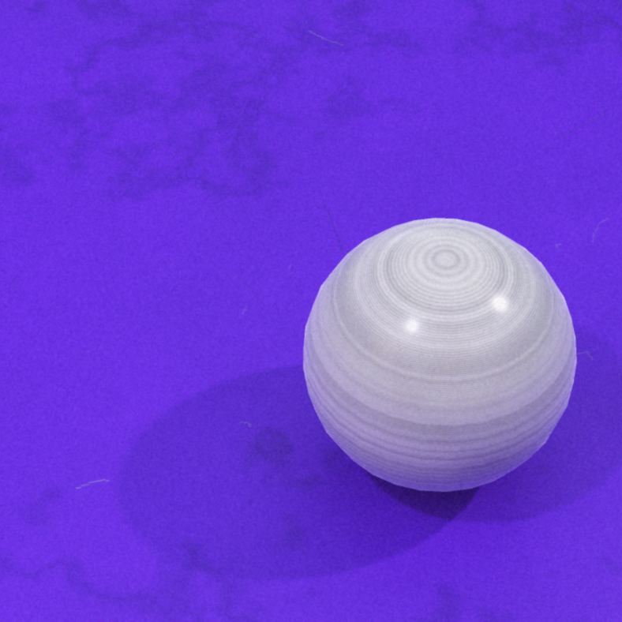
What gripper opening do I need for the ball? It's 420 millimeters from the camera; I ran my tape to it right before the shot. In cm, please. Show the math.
Depth = 42.0 cm (from the question)
Endpoints: (322, 285), (555, 425)
Apparent size = sqrt((555 - 322)**2 + (425 - 285)**2) = 272 px
Focal length ~ 1760 px
Physical size = depth * apparent size / focal length = 42.0 * 272 / 1760 = 6.5 cm
